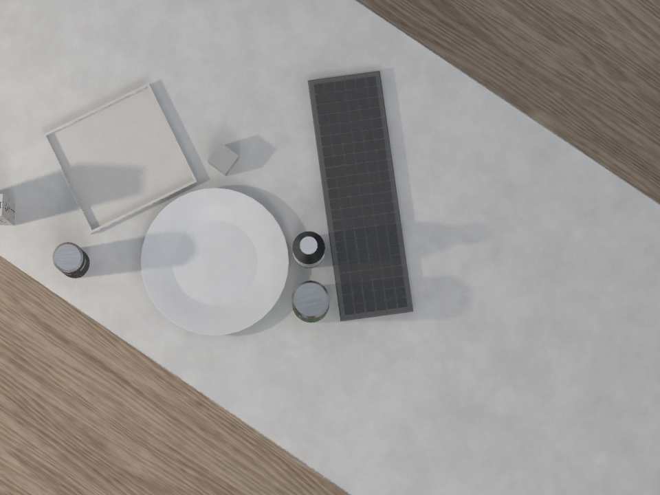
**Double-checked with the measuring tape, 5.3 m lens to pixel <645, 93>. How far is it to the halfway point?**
That would be 2.65 m.

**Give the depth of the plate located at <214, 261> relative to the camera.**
It's 4.55 m away.

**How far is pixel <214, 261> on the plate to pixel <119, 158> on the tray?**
0.25 m

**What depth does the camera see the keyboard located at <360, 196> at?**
Depth: 4.55 m.

